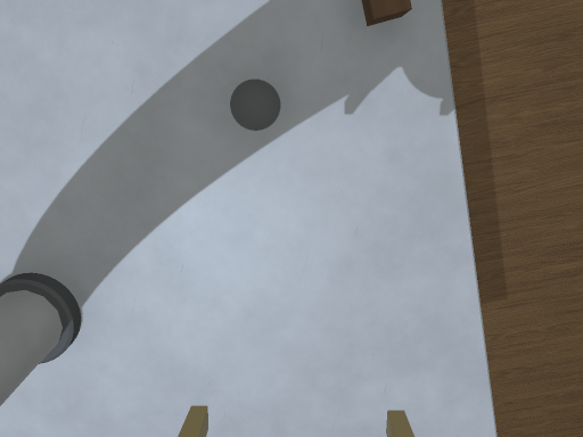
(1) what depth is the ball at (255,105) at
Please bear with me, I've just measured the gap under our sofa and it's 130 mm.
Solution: 398 mm
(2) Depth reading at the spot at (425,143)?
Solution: 445 mm
